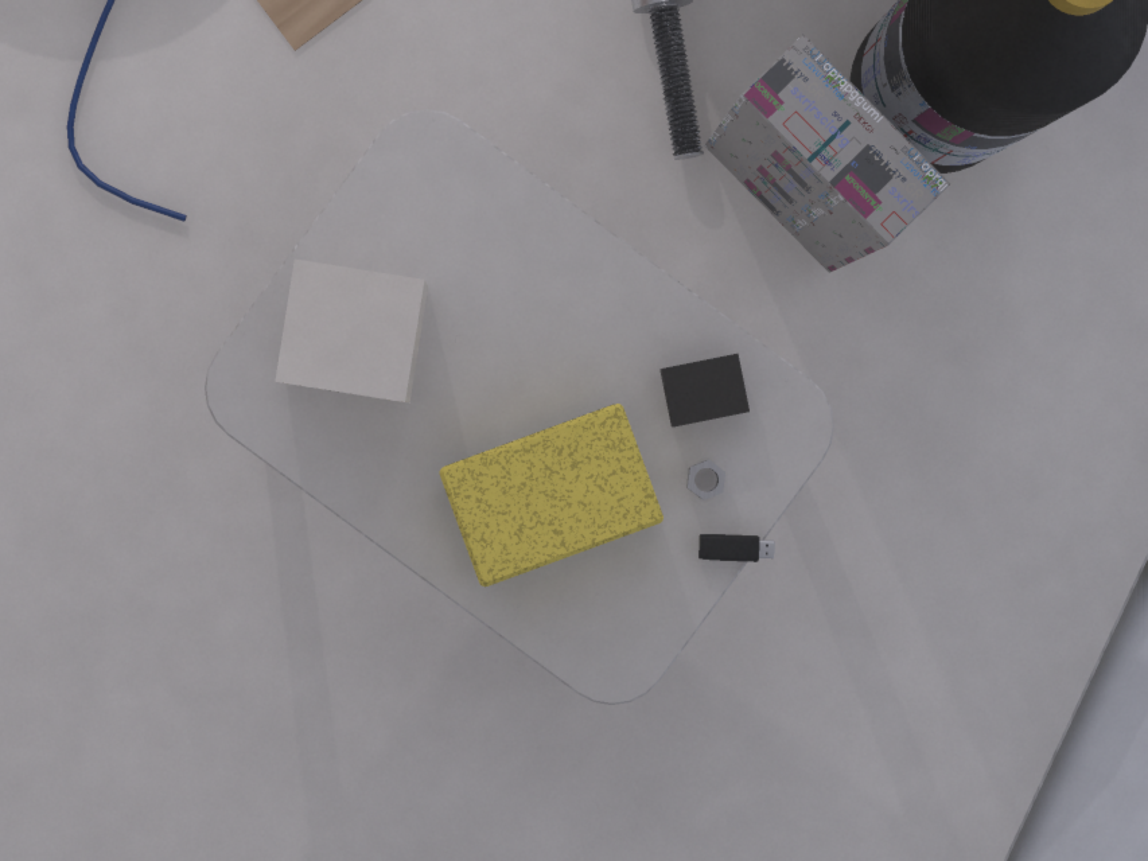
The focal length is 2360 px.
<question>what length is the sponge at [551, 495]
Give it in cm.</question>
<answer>8.5 cm</answer>
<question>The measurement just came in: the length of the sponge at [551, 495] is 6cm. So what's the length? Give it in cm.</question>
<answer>6 cm</answer>
